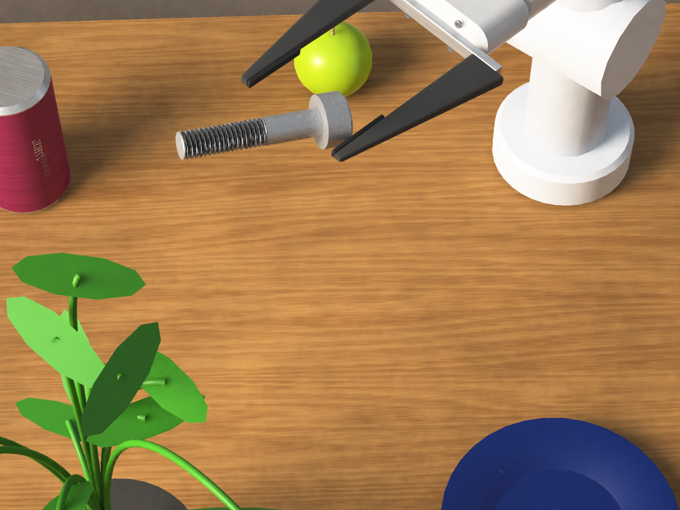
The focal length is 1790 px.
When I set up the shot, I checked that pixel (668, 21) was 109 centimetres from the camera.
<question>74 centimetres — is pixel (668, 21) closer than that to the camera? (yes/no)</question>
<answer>No</answer>
